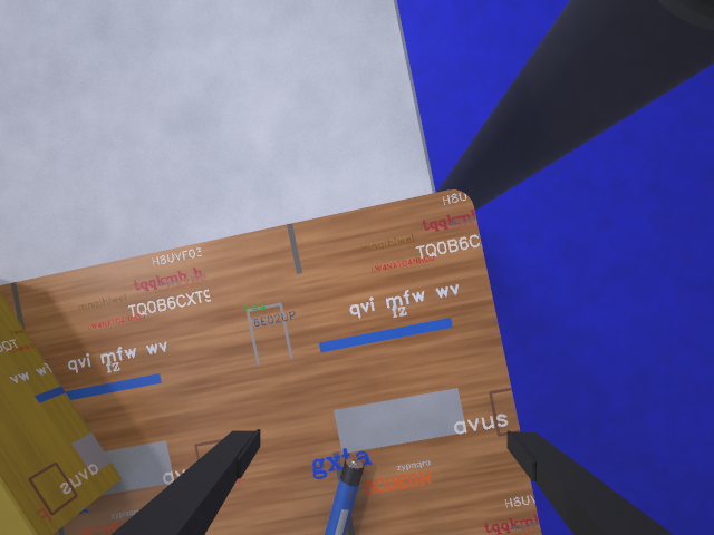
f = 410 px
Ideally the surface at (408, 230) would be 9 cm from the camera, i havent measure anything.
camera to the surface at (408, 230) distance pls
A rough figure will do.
21 cm
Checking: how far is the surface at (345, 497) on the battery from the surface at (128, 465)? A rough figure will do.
12 cm
